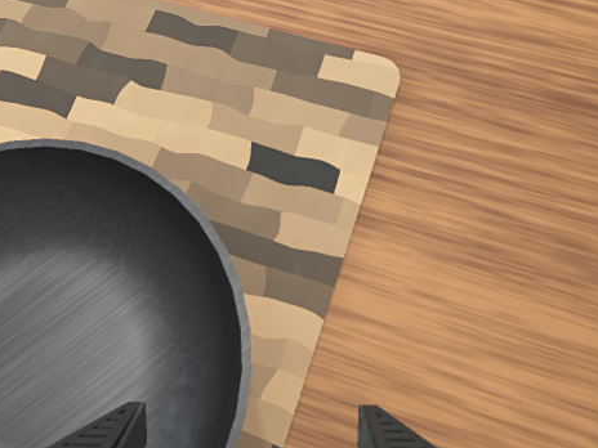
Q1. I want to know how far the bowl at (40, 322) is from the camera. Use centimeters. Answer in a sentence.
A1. The range from the camera to the bowl at (40, 322) is 20.8 centimeters.

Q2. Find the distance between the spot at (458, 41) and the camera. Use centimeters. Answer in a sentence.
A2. Along the camera's viewing axis, the spot at (458, 41) is 23.9 centimeters out.

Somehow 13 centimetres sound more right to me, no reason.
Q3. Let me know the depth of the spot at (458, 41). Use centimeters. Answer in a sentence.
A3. The scene depth at the spot at (458, 41) is 23.9 centimeters.

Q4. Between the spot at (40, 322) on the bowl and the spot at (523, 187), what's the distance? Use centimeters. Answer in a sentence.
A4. A straight line from the spot at (40, 322) on the bowl to the spot at (523, 187) would be 19.1 centimeters long.

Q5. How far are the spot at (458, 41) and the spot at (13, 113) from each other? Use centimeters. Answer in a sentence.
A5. Measured point to point, the spot at (458, 41) and the spot at (13, 113) are 19 centimeters apart.

